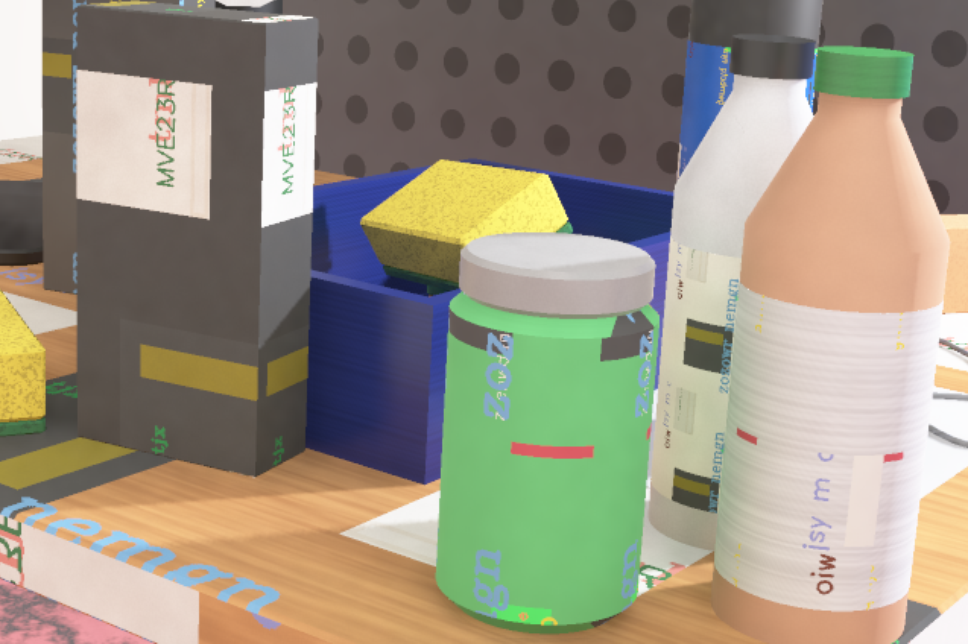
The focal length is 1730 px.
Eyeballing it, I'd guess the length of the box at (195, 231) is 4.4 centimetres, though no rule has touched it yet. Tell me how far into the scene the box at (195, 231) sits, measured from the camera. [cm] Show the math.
True span ≈ 18.5 cm
Edges: (183, 460), (197, 6)
Apparent span = √((197 − 183)² + (460 − 6)²) = 454 px
Depth = focal length × true span ÷ apparent span = 1730 × 18.5 ÷ 454 = 70.5 cm
